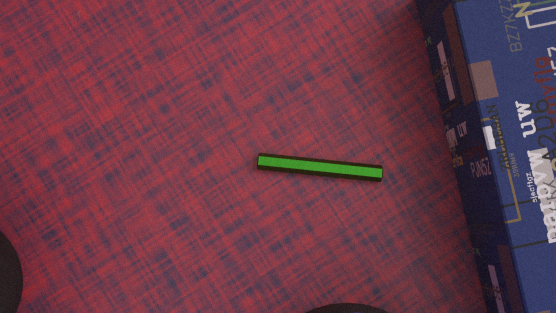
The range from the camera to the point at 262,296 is 334 mm.
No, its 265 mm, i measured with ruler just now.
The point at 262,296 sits 265 mm from the camera.
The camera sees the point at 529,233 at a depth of 222 mm.
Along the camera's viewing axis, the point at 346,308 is 248 mm out.
